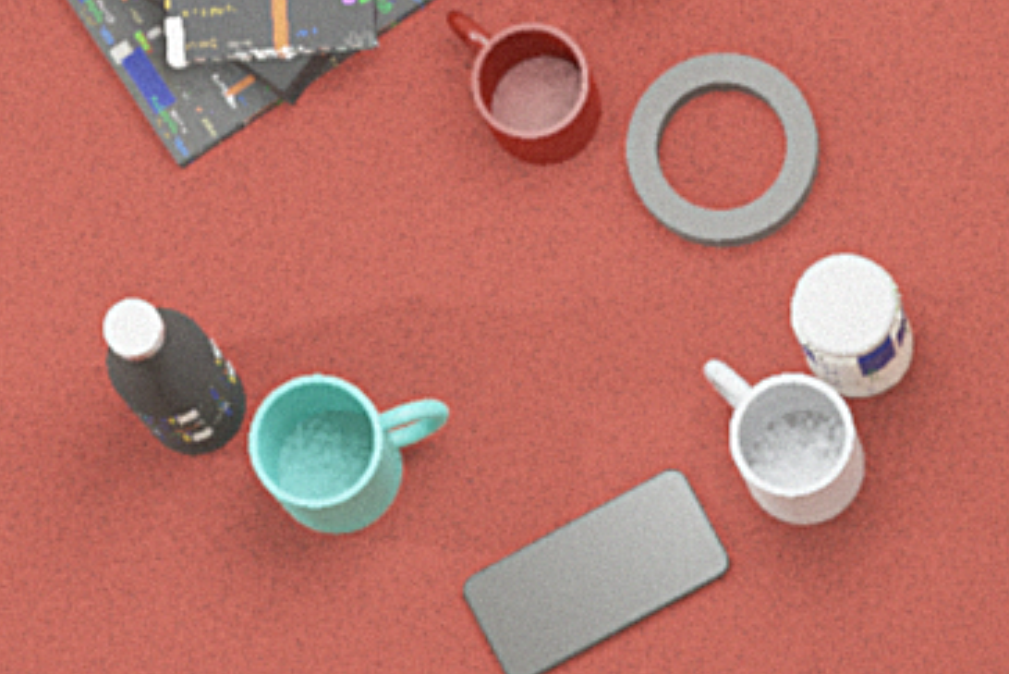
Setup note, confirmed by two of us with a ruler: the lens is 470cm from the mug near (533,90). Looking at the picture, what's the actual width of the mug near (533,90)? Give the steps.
Depth = 470.0 cm, as given
Opposite edges: (475, 98), (584, 58)
Size in pixels = sqrt((584 - 475)**2 + (98 - 58)**2) = 116 px
Focal length ~ 8080 px
Real size = depth * size in pixels / focal length = 470.0 * 116 / 8080 = 6.7 cm
